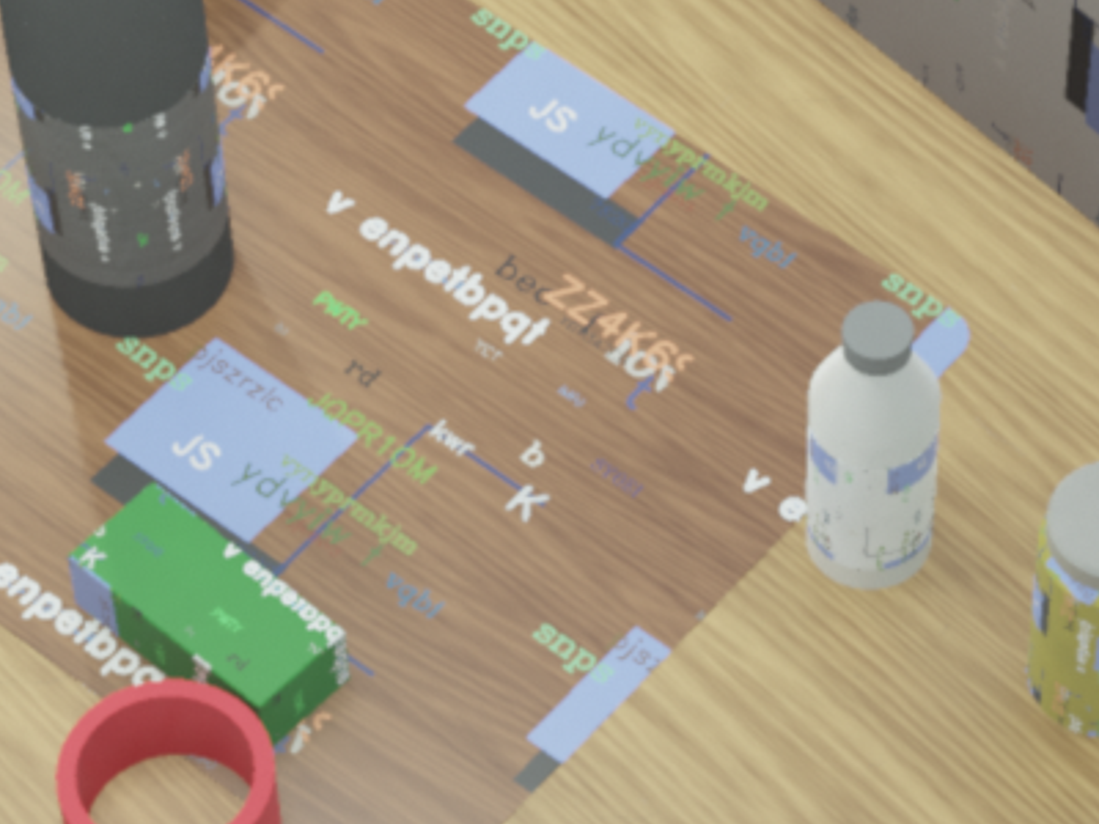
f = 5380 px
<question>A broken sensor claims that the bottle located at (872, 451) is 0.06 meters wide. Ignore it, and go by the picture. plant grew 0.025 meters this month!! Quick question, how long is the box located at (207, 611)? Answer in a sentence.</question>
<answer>The overall length of the box located at (207, 611) works out to 0.12 meters.</answer>
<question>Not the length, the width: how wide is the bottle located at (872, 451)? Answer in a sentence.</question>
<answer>The width across the bottle located at (872, 451) works out to 0.05 meters.</answer>
